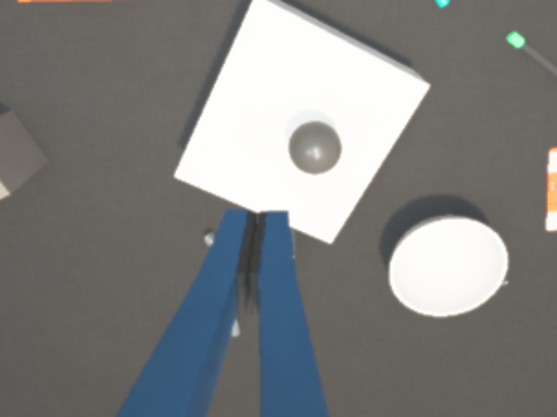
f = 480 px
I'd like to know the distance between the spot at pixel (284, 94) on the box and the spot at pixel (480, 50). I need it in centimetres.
16.8
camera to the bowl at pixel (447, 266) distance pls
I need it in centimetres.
46.9
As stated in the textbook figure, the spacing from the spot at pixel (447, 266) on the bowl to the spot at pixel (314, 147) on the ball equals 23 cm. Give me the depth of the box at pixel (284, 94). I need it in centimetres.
34.7
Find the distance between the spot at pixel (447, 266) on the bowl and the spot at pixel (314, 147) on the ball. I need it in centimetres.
23
